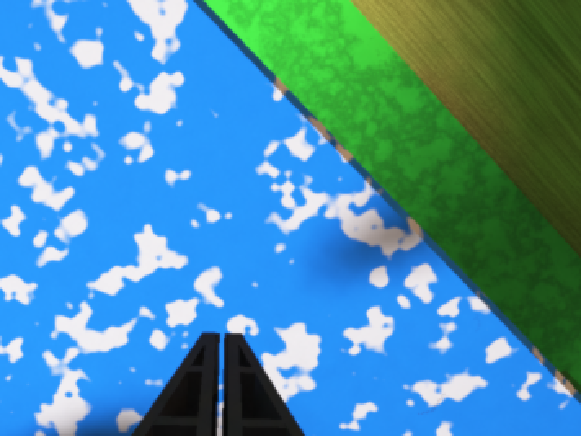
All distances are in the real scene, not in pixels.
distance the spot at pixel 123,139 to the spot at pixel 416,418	119 millimetres
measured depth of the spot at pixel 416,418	190 millimetres
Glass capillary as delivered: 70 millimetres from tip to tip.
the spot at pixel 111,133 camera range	158 millimetres
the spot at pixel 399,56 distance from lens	918 millimetres
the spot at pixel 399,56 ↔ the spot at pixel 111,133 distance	814 millimetres
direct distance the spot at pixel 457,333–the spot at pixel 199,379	84 millimetres
